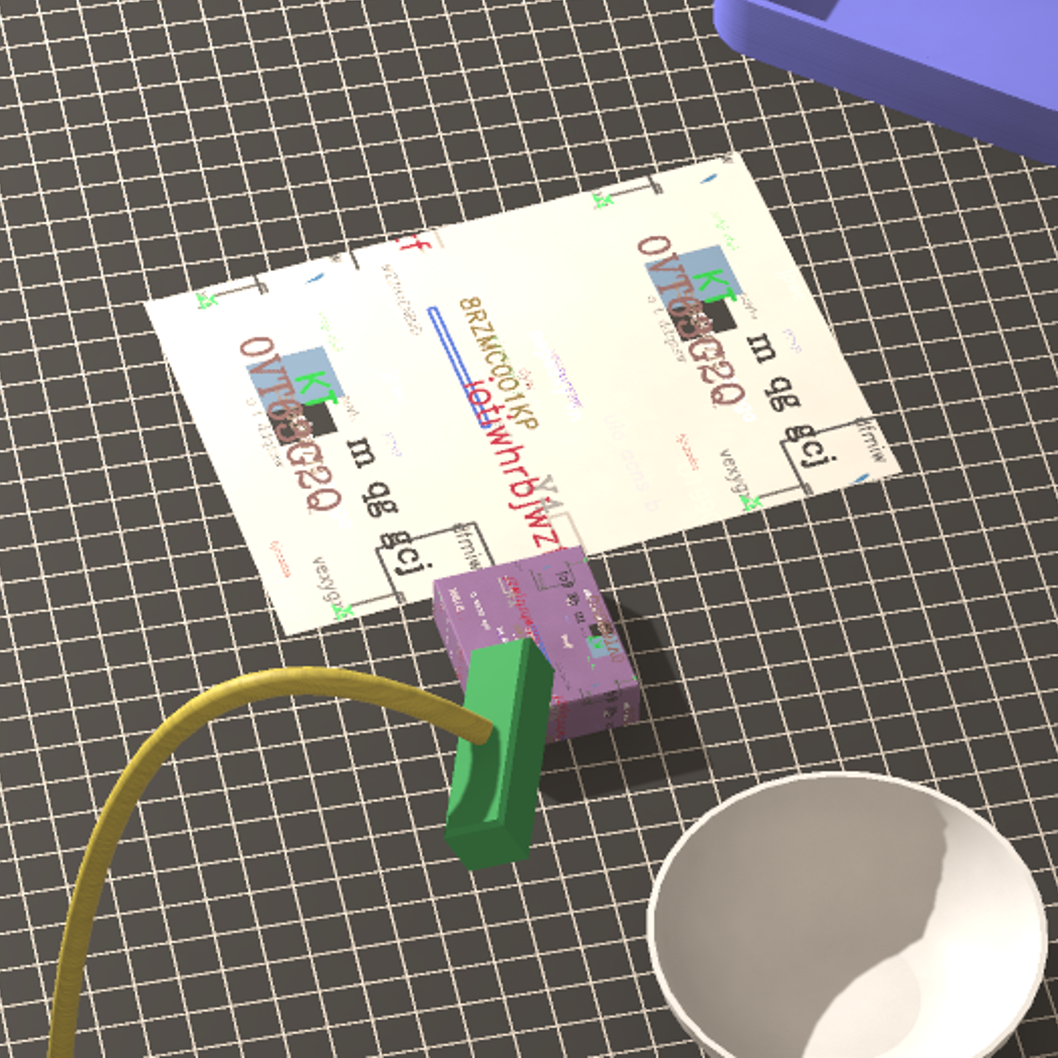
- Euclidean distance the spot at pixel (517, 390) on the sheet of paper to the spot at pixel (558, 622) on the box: 0.16 m
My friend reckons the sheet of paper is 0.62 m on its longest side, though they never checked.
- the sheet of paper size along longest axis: 0.29 m
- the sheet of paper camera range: 3.31 m
